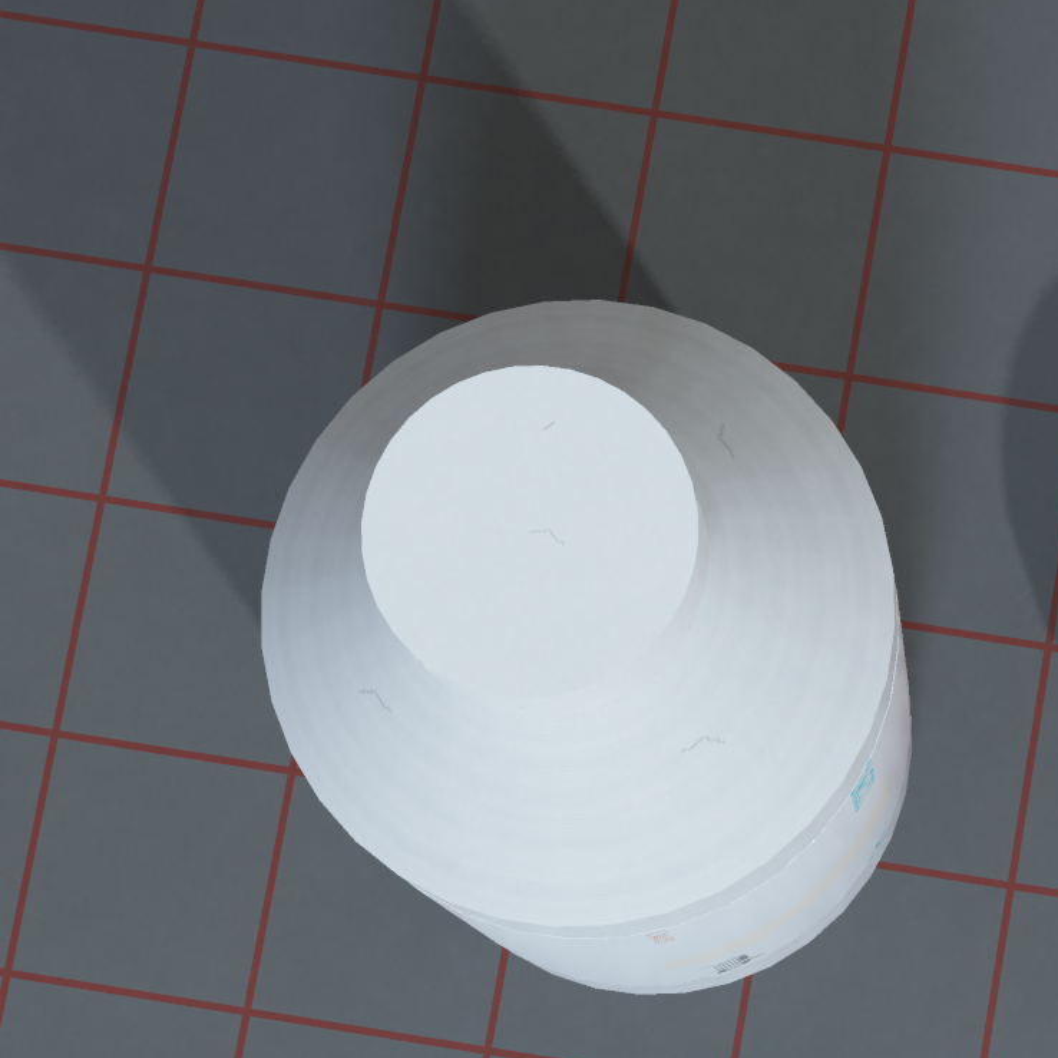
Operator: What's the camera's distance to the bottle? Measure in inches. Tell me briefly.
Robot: Roughly 14.2 in from the viewpoint.
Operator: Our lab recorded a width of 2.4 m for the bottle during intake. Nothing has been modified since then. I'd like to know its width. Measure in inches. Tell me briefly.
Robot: Roughly 2.4 in. The 2.4 m figure must have the wrong number or unit.
